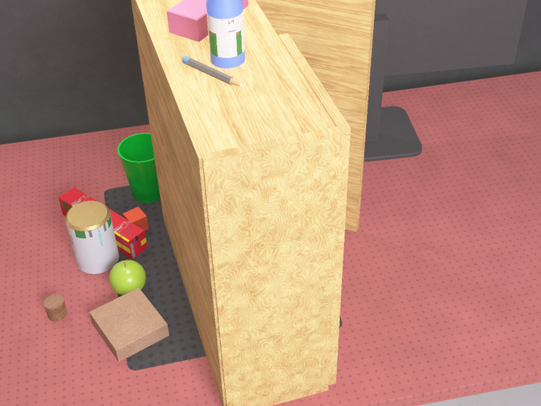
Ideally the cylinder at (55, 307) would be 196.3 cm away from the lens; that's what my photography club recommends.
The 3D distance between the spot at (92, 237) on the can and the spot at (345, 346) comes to 44.7 cm.
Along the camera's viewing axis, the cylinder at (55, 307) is 126.6 cm out.
